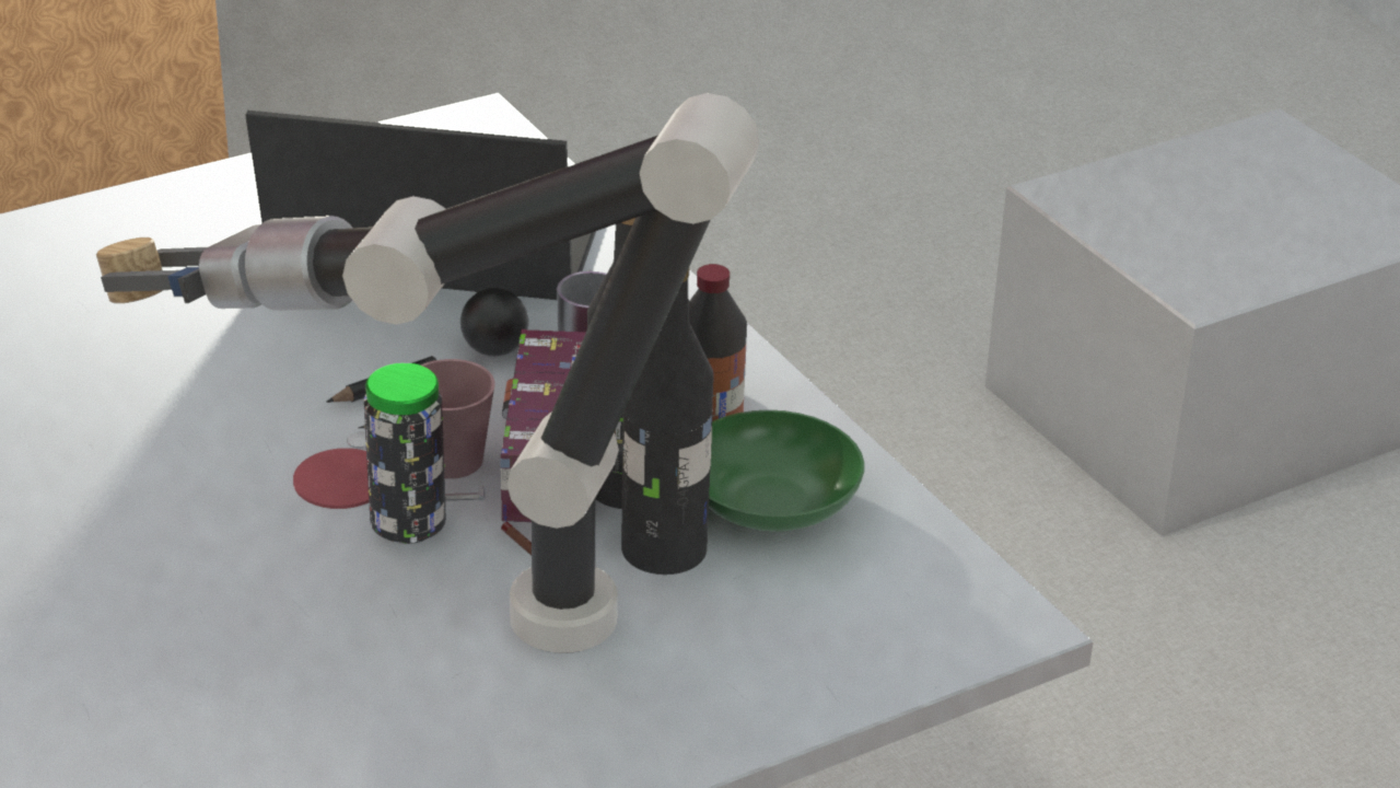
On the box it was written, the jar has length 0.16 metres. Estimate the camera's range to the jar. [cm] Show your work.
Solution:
Actual size = 16.0 cm, as given
Endpoints: (400, 363), (410, 543)
Apparent size = √((410 - 400)² + (543 - 363)²) = 180 px
Focal length ≈ 2620 px
Distance = focal length · actual size / apparent size = 2620 · 16.0 / 180 = 232.9 cm
